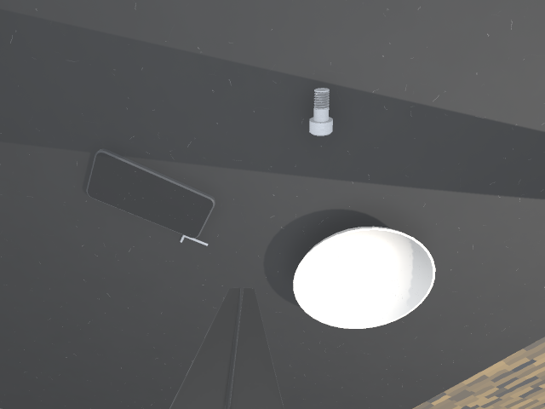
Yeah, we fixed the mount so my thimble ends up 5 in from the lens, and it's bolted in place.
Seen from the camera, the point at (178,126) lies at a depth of 14.1 in.
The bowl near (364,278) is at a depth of 18.6 in.
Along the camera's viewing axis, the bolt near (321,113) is 12.9 in out.
